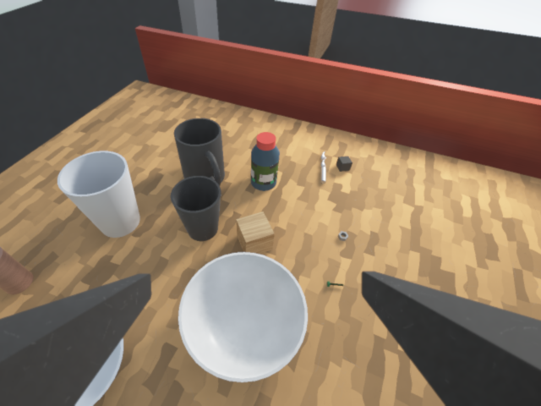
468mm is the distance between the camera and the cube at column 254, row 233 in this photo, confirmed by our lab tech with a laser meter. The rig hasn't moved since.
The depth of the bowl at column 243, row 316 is 424mm.
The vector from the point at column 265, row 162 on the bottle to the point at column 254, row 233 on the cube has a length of 145mm.
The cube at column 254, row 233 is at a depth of 468mm.
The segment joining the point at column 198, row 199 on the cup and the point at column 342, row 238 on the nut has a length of 266mm.
